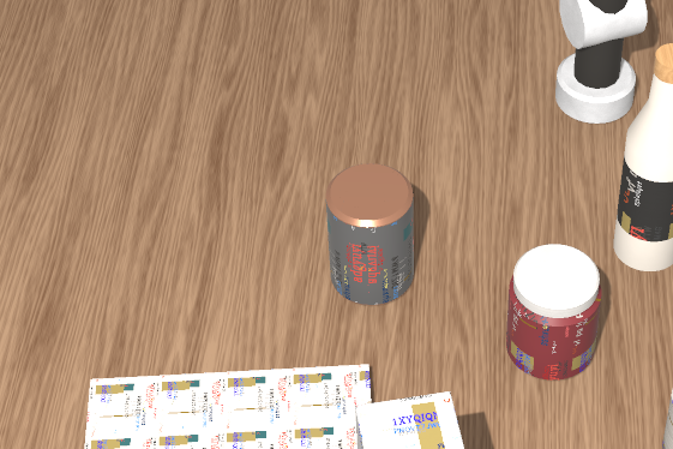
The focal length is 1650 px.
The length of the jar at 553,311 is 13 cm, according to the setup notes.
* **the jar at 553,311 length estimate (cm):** 13
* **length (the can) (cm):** 14
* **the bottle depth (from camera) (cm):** 157
